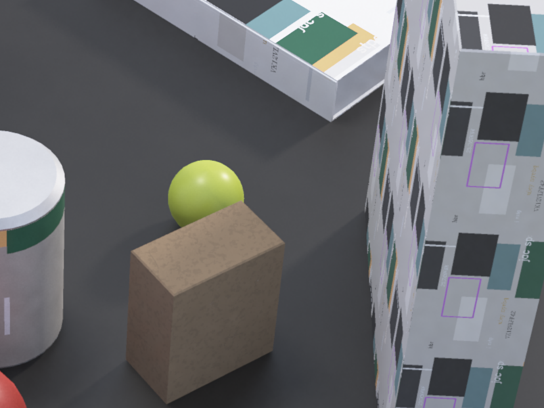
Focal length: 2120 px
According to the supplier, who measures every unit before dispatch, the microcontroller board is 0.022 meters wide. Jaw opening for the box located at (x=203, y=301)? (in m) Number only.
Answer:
0.093
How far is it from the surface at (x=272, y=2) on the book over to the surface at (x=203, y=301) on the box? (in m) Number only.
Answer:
0.298
